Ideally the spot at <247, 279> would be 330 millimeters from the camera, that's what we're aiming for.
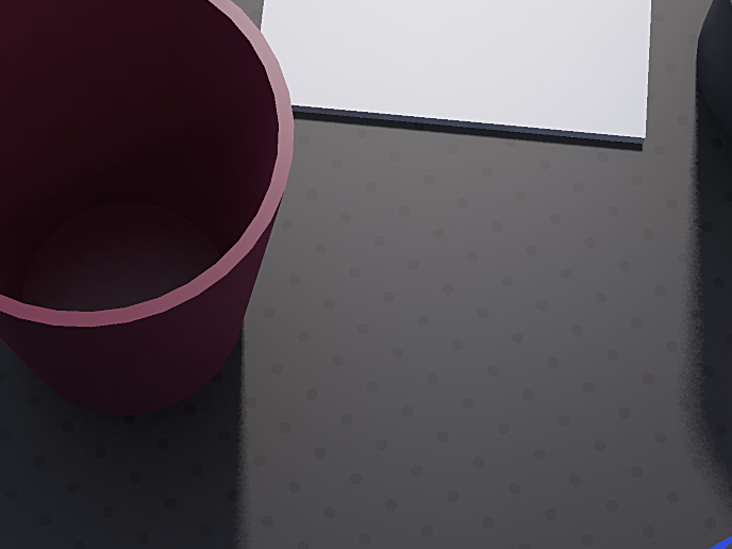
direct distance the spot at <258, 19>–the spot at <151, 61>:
85 millimeters
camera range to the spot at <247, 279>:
406 millimeters
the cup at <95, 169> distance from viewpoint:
468 millimeters
